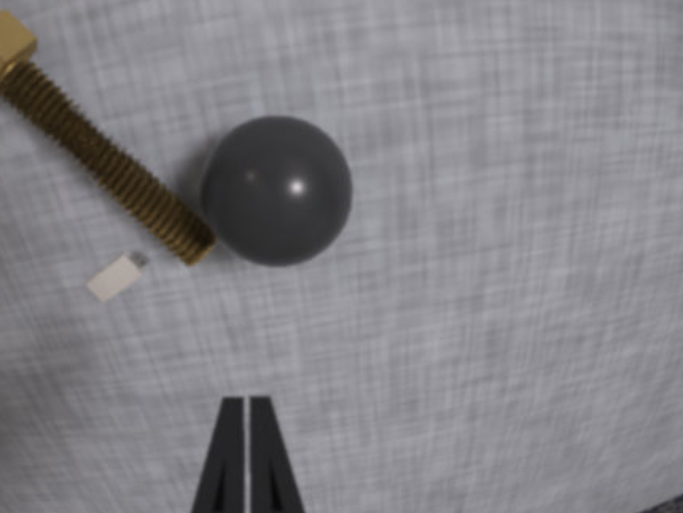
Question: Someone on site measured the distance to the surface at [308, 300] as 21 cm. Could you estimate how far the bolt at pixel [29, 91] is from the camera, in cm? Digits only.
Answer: 13.1

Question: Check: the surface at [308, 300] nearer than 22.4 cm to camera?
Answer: Yes

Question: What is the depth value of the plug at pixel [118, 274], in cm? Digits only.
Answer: 18.4

